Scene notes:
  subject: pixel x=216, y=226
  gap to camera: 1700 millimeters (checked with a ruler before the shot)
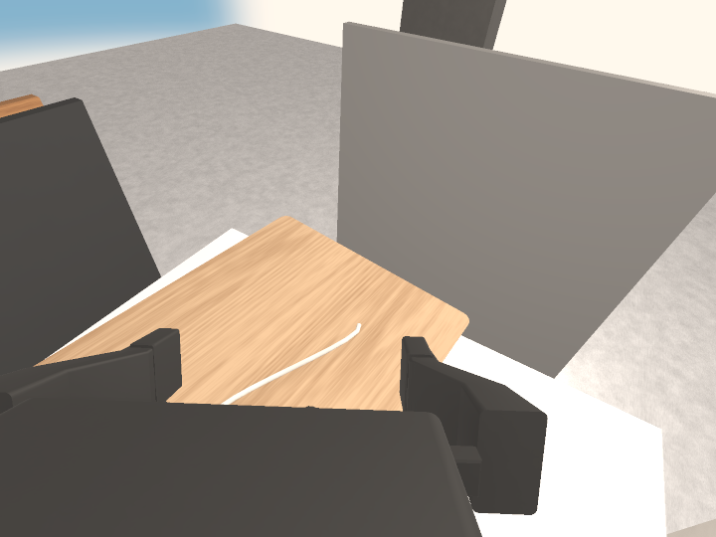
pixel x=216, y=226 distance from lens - 1700 millimeters
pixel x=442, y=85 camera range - 525 millimeters
